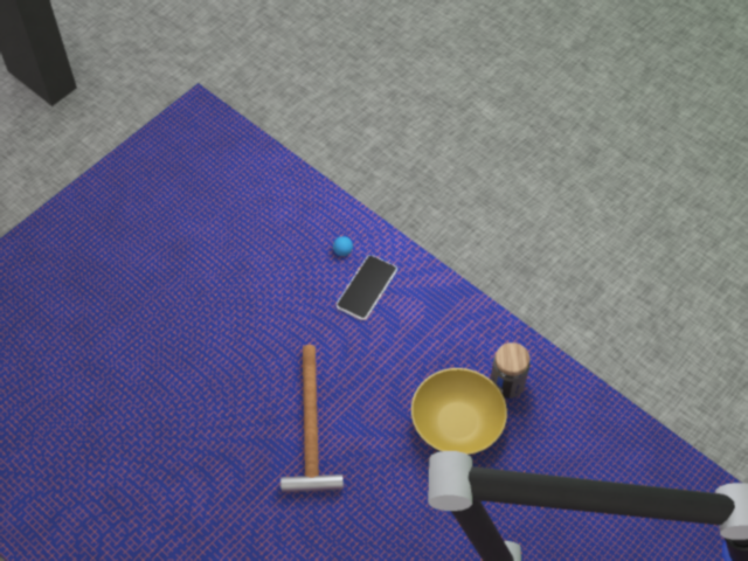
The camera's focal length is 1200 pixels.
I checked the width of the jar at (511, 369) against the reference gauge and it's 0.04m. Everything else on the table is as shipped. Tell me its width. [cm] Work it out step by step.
Physical size ≈ 4.0 cm (from the question)
No estimate is needed, so the answer is 4.0 cm.
